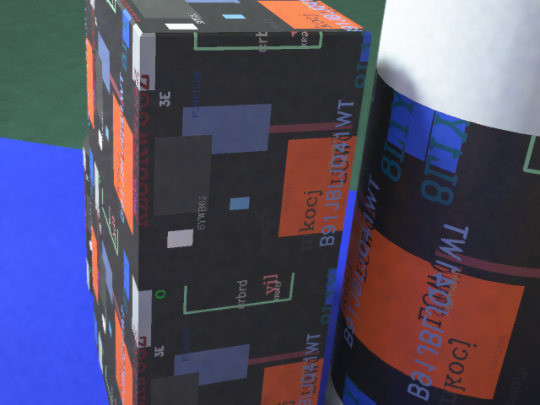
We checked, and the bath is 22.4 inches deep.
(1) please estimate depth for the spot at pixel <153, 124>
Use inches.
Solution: About 7.5 inches.
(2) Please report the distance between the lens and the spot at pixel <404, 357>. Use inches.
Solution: About 9.1 inches.
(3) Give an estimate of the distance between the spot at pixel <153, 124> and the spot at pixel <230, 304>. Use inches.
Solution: About 2.5 inches.
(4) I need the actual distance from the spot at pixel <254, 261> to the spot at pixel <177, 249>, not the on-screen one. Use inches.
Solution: About 1 inch.
